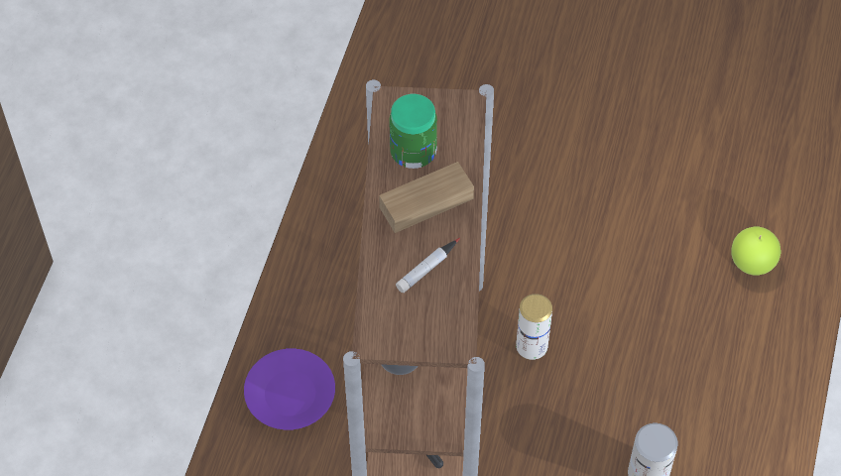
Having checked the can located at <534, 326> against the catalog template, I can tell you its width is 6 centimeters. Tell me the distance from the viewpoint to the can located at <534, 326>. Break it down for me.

Physical span = 6.0 cm (given)
Edge pixels: (518, 324), (550, 328)
Span in the image = √((550 - 518)² + (328 - 324)²) = 32 px
Focal length ≈ 1790 px
Depth = focal length × physical span / span in the image = 1790 × 6.0 / 32 = 335.6 cm
